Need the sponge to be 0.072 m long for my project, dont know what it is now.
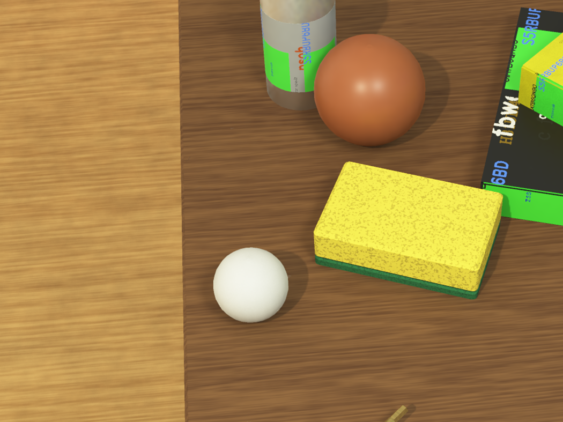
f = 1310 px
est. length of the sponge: 0.095 m
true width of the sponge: 0.064 m
